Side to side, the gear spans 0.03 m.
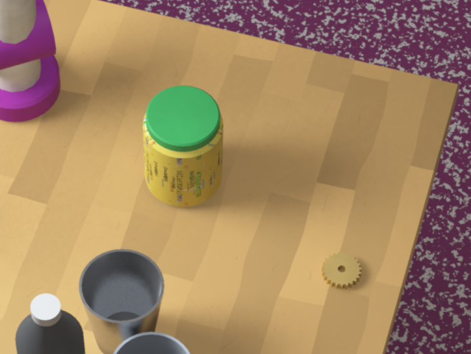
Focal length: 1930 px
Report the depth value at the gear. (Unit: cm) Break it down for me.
True size = 3.0 cm (as stated)
Edge pixels: (321, 268), (360, 273)
Apparent size = √((360 − 321)² + (273 − 268)²) = 39 px
Distance = focal length × true size ÷ apparent size = 1930 × 3.0 ÷ 39 = 148.5 cm
